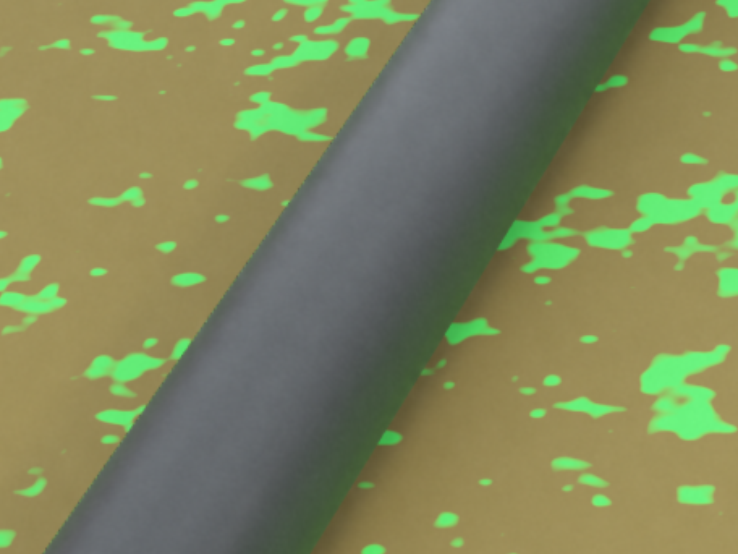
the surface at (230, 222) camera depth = 55.8 centimeters.
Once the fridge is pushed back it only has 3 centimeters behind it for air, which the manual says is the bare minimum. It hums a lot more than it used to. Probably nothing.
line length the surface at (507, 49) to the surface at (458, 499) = 7.1 centimeters.
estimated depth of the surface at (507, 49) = 54.1 centimeters.
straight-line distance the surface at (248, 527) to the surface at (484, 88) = 9.3 centimeters.
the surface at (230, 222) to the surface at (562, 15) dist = 5.1 centimeters.
